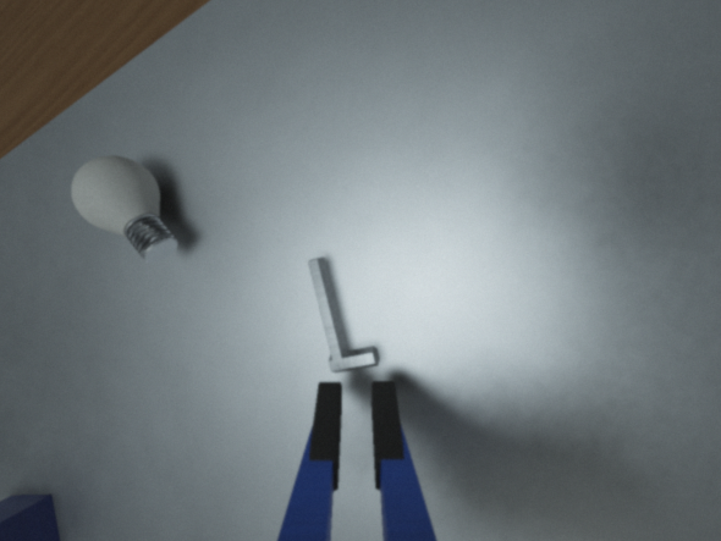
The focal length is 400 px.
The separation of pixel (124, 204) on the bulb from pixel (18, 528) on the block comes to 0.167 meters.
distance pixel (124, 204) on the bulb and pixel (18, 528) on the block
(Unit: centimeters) 16.7
